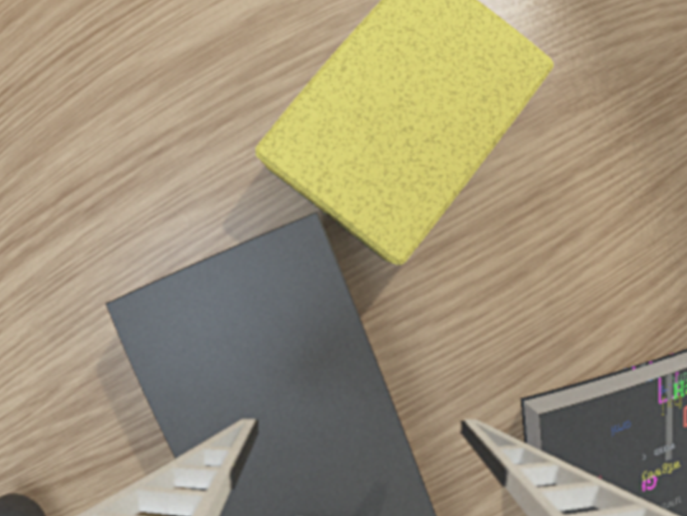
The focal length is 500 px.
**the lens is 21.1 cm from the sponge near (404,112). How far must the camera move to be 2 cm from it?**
19.1 cm

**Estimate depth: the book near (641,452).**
about 23.1 cm

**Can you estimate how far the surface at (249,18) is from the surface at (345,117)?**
about 9.4 cm

